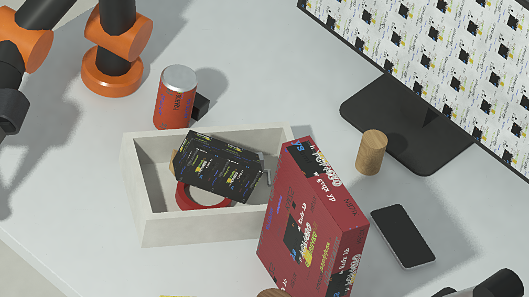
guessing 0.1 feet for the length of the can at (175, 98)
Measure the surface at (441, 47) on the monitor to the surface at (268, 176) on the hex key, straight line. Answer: approximately 1.3 feet
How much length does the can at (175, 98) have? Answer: approximately 0.4 feet
